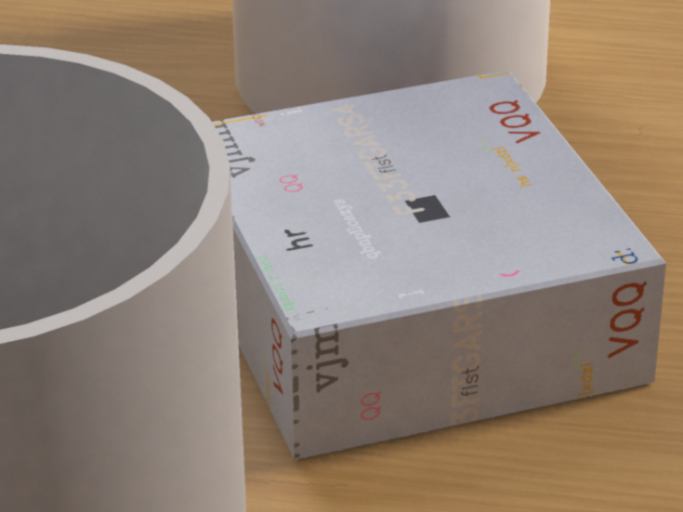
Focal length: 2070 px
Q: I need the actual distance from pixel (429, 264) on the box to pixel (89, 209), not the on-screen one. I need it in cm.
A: Roughly 7 centimeters
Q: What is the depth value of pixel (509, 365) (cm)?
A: Roughly 39 centimeters
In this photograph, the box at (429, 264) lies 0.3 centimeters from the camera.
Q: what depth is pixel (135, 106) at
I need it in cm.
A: Roughly 33 centimeters
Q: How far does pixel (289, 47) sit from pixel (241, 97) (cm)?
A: Roughly 3 centimeters
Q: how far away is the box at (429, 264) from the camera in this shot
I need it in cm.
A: It looks closer to 39 centimeters, so I'd double-check that 0.3 centimeters.
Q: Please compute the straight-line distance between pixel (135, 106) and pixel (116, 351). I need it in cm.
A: Roughly 6 centimeters
